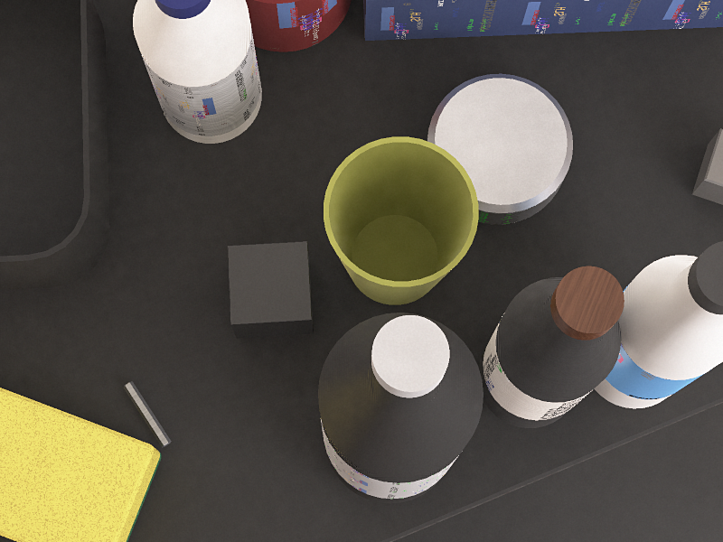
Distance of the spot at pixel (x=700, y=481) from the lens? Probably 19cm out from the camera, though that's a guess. Its depth is about 174.2cm.
